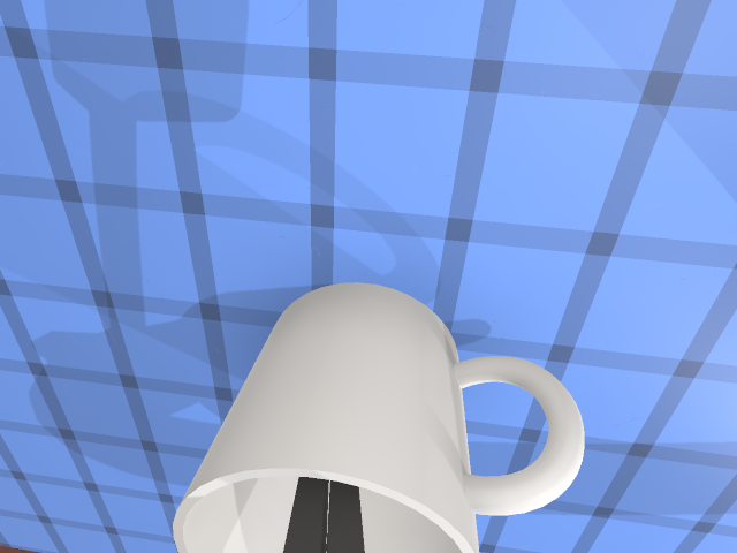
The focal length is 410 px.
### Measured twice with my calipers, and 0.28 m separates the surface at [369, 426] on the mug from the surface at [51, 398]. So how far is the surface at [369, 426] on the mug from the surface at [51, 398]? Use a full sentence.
The distance from the surface at [369, 426] on the mug to the surface at [51, 398] is 0.28 m.

